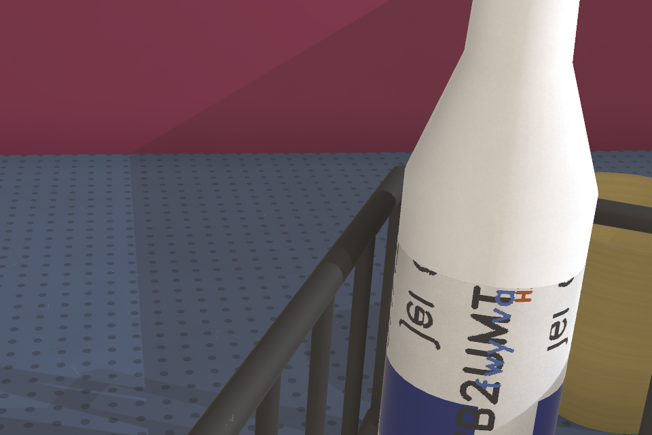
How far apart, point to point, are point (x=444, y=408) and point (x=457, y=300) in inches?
1.5 in
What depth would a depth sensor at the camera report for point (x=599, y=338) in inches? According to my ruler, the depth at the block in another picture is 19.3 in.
16.5 in
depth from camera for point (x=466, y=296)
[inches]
12.1 in
